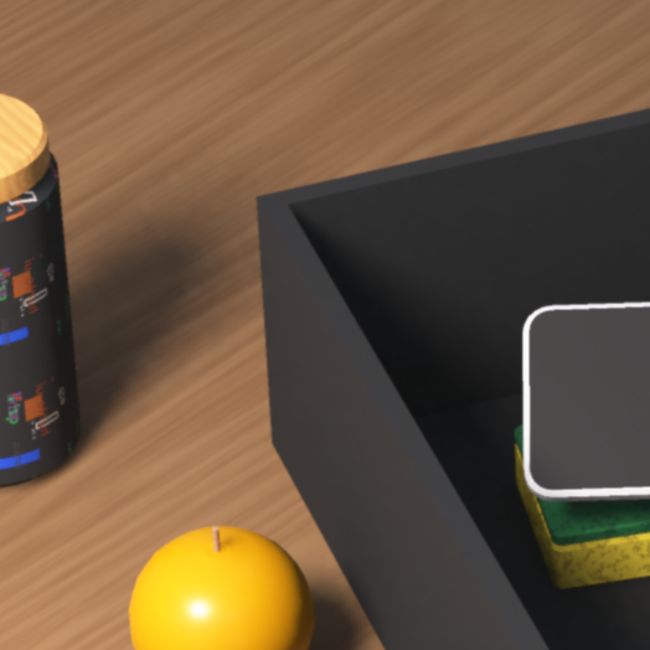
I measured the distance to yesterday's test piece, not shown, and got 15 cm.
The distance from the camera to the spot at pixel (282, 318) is 210 cm.
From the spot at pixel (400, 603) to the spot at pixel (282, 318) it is 14 cm.
